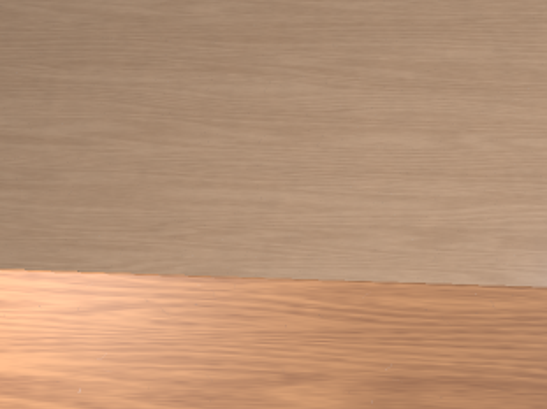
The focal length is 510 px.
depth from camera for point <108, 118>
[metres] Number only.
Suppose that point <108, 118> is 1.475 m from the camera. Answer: 1.475
